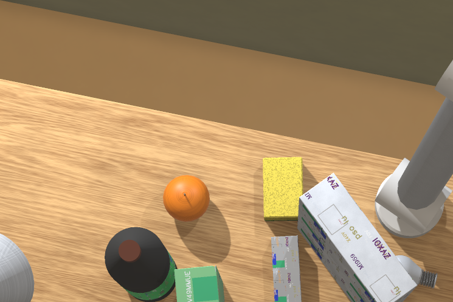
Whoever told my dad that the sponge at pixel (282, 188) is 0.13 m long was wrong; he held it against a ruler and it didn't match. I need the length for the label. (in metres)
0.1 m
